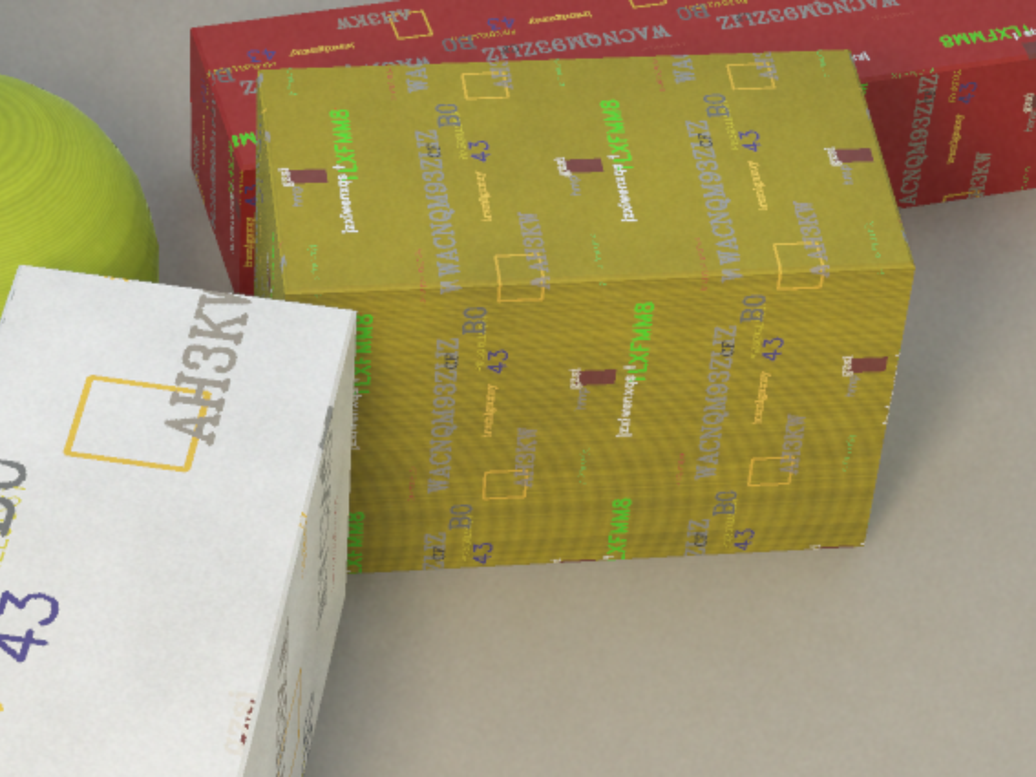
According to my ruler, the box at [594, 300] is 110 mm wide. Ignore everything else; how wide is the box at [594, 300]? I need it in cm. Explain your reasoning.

Actual size = 11.0 cm (as stated)
Answer: 11.0 cm
